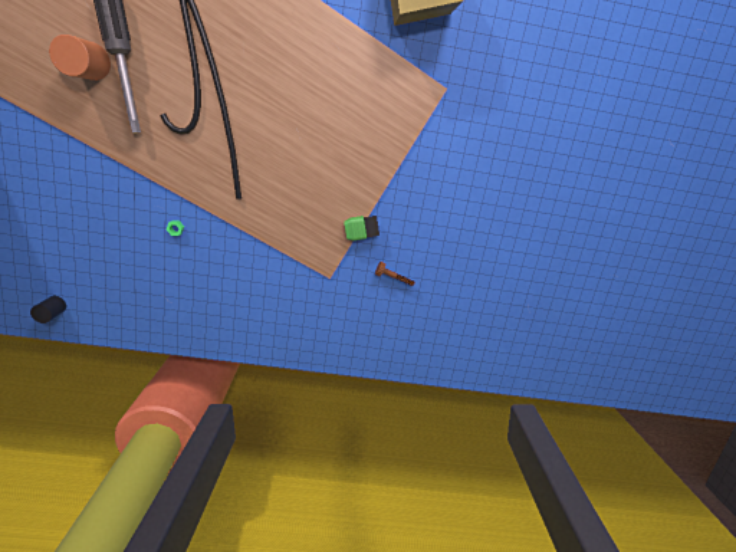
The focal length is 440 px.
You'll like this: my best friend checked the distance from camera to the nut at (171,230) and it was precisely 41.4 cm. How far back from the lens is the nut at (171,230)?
41.4 cm
